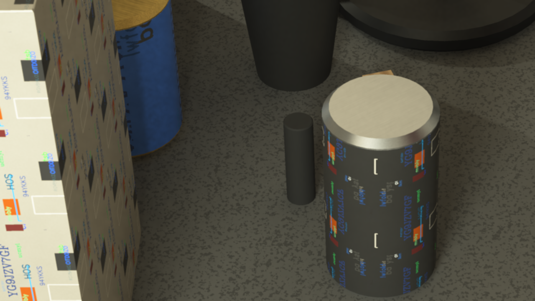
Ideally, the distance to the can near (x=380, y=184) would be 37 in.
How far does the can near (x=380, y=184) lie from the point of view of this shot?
35.5 in
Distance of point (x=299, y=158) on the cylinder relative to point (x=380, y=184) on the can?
4.4 in
